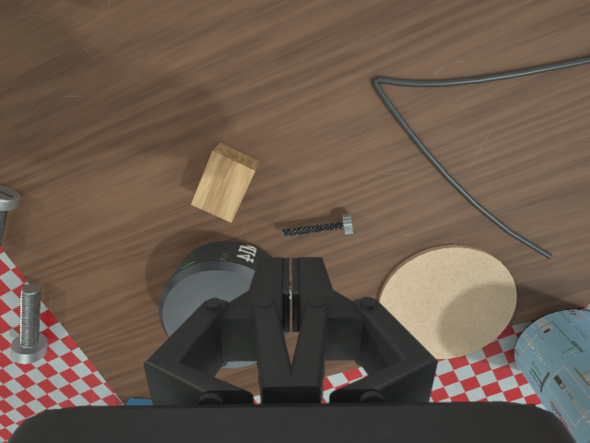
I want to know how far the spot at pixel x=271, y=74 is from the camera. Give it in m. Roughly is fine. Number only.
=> 0.22
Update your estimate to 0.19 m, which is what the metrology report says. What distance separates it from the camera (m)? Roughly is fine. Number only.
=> 0.19
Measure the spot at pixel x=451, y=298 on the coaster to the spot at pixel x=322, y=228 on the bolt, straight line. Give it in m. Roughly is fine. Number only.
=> 0.09
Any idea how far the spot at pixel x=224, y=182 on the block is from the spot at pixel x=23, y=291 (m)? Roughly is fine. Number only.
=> 0.15
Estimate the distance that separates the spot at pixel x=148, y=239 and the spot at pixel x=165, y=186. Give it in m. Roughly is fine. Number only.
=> 0.04
